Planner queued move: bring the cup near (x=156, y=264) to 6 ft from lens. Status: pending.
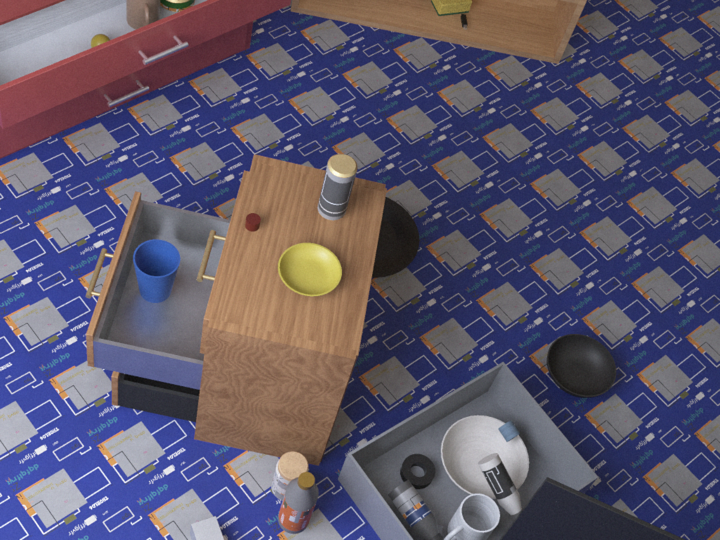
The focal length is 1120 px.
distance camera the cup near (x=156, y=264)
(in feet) 7.3
